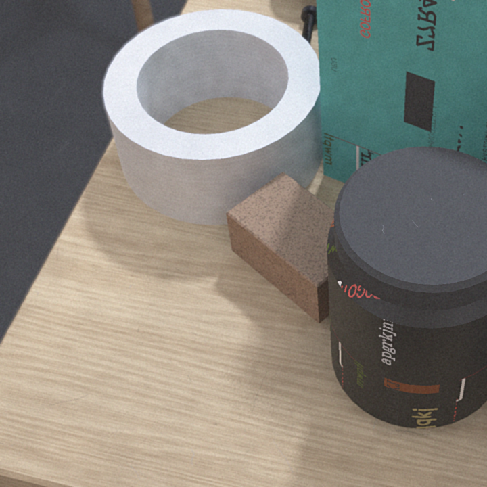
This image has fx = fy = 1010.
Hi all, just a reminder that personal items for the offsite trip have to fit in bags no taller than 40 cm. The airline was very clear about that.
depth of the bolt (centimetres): 59
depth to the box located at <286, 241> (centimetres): 46
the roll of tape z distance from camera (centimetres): 55
